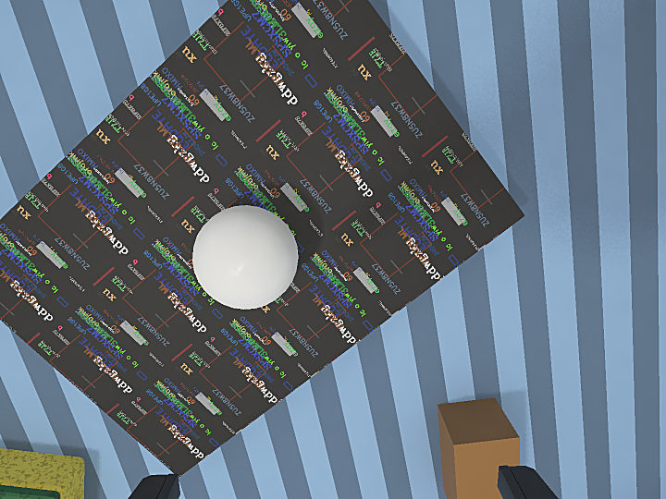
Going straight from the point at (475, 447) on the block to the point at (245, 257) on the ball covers 15 cm.
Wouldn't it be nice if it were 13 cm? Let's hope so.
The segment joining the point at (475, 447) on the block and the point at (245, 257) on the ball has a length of 15 cm.
